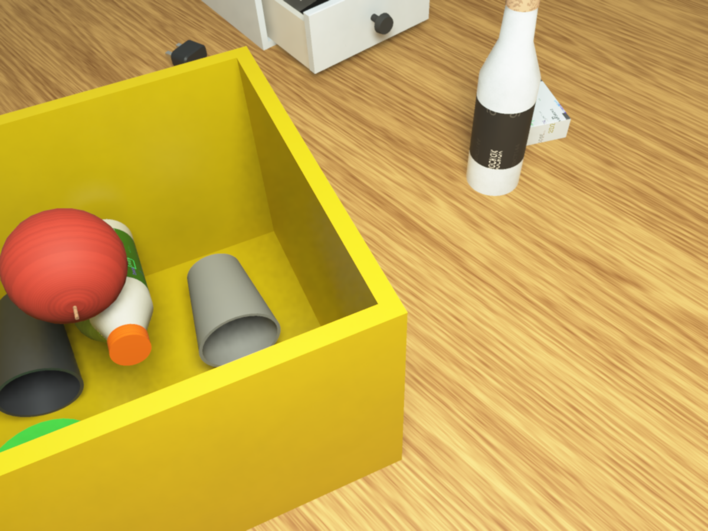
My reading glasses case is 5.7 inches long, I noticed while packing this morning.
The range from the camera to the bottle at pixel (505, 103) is 25 inches.
